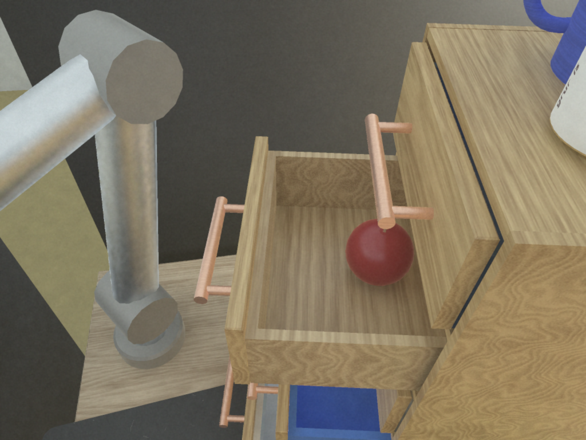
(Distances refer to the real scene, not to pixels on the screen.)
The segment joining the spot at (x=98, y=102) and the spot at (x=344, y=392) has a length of 42 cm.
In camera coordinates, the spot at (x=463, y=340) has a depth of 26 cm.
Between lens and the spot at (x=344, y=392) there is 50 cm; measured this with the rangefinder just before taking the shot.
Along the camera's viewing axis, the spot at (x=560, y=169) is 21 cm out.
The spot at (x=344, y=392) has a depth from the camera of 50 cm.
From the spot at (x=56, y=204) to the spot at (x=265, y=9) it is 156 cm.
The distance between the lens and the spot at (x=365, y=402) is 49 cm.
